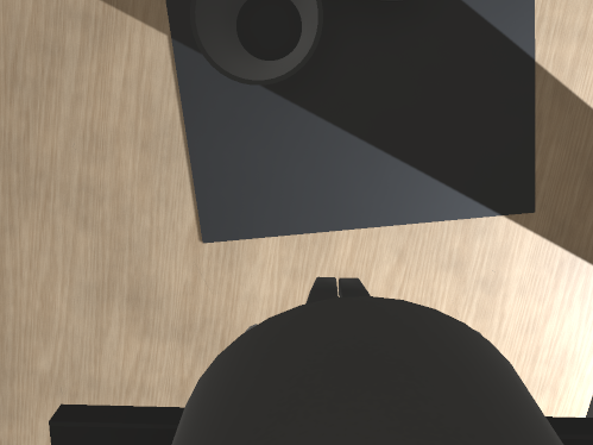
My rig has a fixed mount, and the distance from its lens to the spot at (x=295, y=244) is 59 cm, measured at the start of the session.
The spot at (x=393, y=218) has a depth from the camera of 57.7 cm.
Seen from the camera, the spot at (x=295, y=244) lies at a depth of 59 cm.
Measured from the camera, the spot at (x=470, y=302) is 60 cm away.
